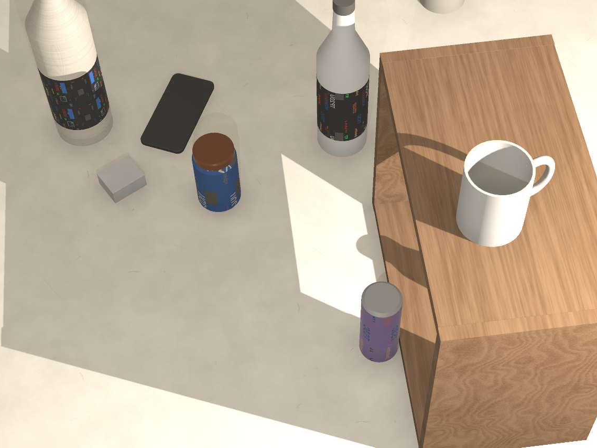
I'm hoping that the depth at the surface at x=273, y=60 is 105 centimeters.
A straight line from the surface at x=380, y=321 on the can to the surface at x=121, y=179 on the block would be 48 centimeters long.
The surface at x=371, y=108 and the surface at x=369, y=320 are 45 centimeters apart.
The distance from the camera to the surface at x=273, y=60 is 190 centimeters.
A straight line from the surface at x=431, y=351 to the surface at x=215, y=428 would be 31 centimeters long.
